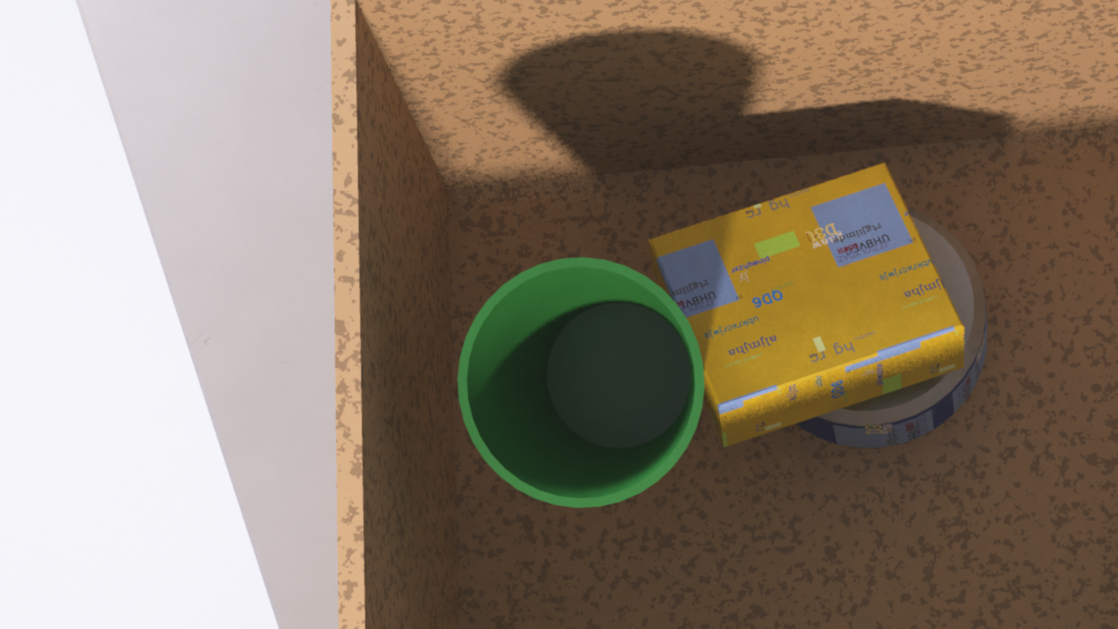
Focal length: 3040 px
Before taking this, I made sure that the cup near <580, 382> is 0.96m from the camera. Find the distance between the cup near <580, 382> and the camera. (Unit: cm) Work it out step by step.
Distance from the camera ≈ 96.0 cm (given)
Answer: 96.0 cm
